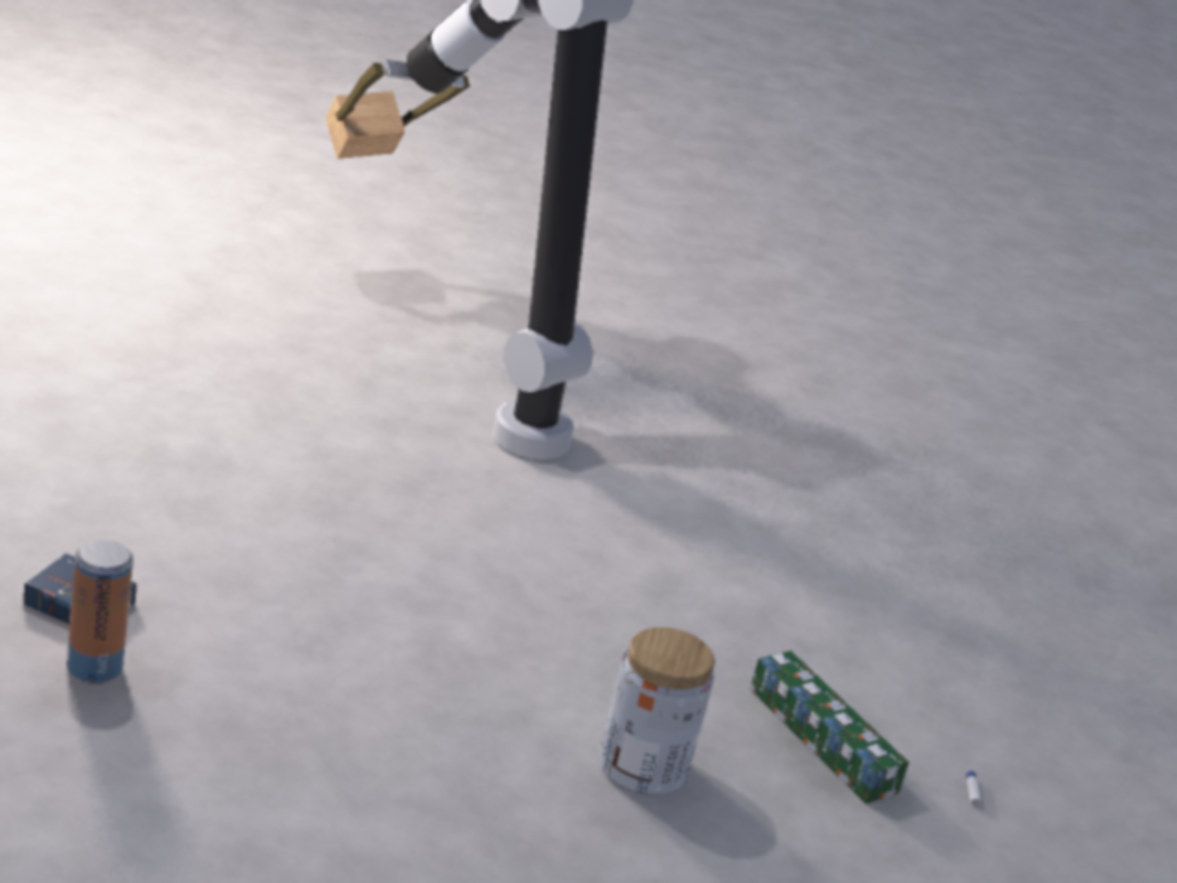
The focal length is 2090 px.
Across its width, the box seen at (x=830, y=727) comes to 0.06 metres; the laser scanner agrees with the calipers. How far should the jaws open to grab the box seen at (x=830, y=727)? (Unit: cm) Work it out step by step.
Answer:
True size = 6.0 cm (your figure)
So the width is 6.0 cm.
